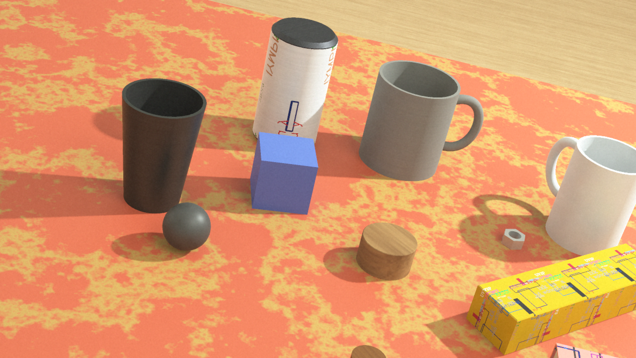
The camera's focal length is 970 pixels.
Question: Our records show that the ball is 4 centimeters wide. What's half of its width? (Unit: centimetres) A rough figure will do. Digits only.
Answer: 2

